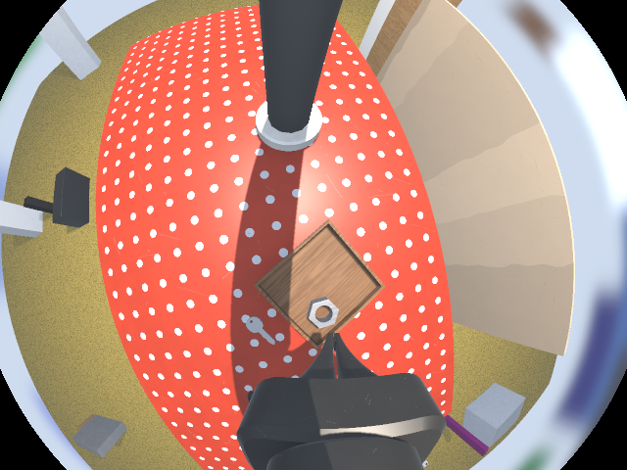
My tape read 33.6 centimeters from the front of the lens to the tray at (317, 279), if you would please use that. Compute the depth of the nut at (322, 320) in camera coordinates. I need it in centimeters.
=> 31.8 cm.
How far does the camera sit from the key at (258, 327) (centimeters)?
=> 31.4 cm.
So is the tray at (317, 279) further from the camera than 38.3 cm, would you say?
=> No.
